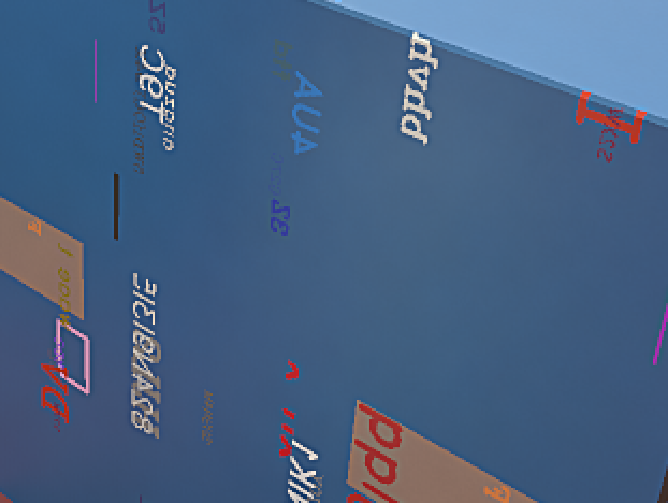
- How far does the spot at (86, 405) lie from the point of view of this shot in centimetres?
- around 32.3 centimetres
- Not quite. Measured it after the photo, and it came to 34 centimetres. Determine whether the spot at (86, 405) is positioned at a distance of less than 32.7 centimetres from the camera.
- nope
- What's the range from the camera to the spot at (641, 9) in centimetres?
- around 24.8 centimetres
